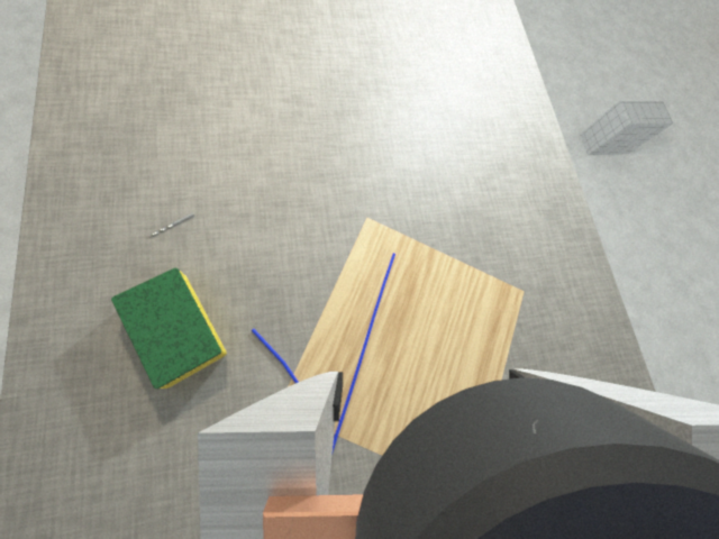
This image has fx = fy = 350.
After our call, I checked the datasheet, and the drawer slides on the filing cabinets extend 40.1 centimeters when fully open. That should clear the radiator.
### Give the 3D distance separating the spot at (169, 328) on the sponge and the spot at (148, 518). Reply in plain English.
A straight line from the spot at (169, 328) on the sponge to the spot at (148, 518) would be 18.2 centimeters long.

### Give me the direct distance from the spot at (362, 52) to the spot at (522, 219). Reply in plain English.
The straight-line distance between the spot at (362, 52) and the spot at (522, 219) is 36.7 centimeters.

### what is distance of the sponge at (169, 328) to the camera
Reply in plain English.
The camera is separated from the sponge at (169, 328) by 36.1 centimeters.

